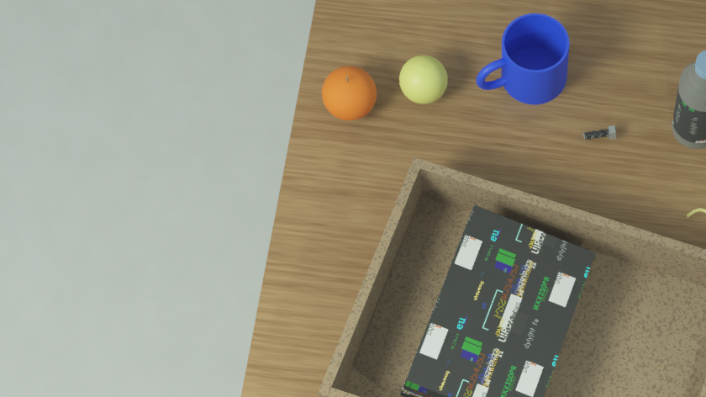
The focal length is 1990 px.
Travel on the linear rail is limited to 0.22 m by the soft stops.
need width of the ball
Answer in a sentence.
Measured across, the ball comes to 0.06 m.
